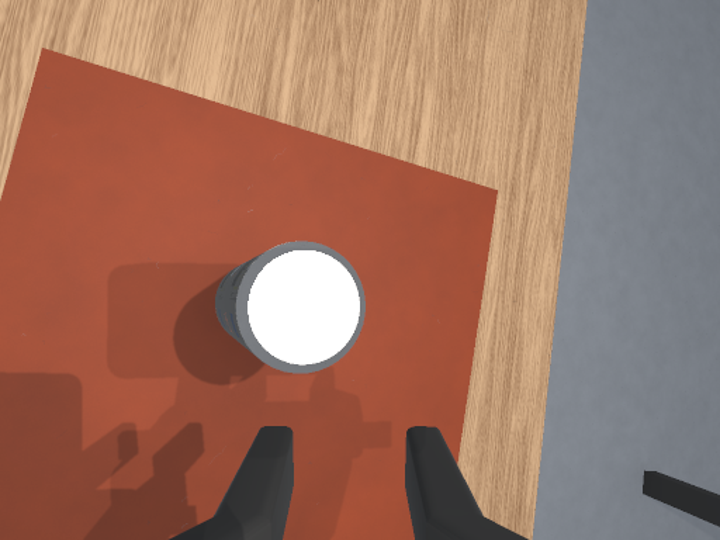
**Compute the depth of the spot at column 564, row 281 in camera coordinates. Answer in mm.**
1414 millimeters

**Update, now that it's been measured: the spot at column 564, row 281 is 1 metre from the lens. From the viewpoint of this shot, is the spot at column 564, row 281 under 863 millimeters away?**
no

